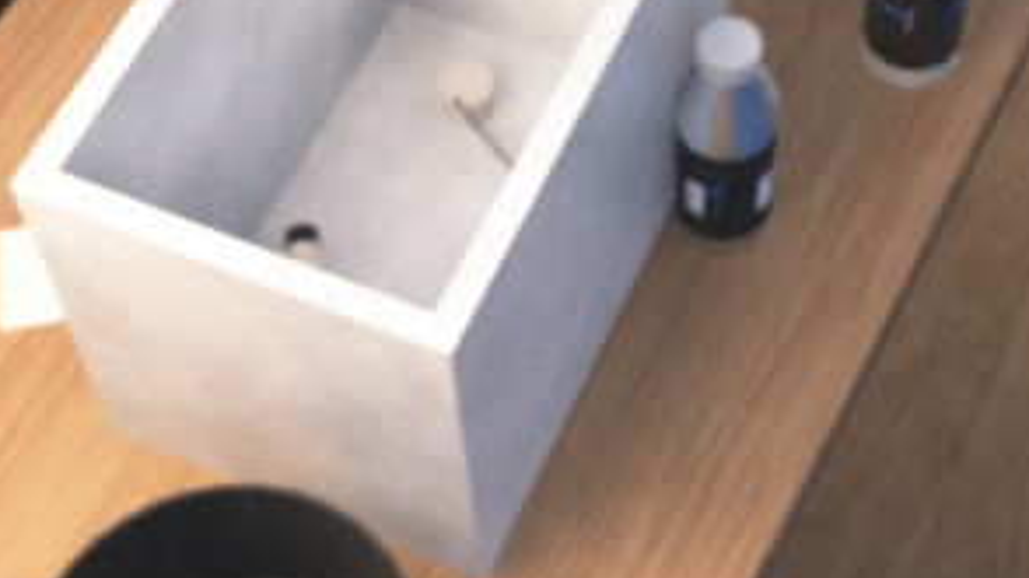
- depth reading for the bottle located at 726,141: 1.129 m.
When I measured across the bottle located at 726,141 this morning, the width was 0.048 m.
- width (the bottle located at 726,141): 0.048 m.
